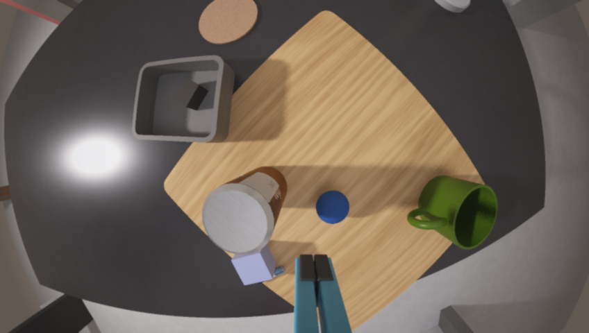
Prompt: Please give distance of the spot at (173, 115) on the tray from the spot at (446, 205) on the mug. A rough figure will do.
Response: 14 inches

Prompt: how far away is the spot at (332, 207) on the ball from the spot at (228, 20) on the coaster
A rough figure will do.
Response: 11 inches

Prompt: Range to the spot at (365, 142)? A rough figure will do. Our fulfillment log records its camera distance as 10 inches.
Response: 10 inches

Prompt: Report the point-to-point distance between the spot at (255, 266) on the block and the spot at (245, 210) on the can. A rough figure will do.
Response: 5 inches

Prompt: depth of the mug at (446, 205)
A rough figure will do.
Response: 8 inches

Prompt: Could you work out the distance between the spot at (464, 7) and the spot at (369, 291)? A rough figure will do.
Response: 18 inches

